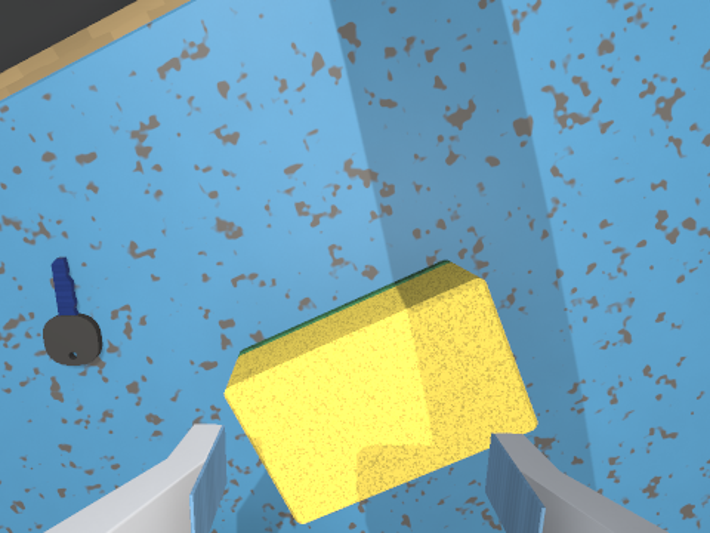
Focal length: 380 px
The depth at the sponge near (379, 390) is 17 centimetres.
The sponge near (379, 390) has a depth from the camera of 17 centimetres.
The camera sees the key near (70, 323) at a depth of 18 centimetres.
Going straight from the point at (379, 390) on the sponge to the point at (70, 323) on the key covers 16 centimetres.
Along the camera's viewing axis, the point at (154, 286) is 19 centimetres out.
